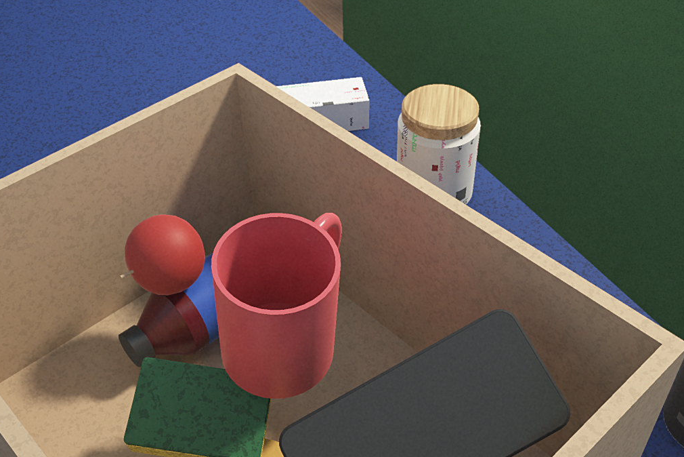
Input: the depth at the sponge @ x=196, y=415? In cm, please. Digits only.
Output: 53.3
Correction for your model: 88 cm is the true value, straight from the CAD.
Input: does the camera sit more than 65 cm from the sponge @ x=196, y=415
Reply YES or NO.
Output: YES.
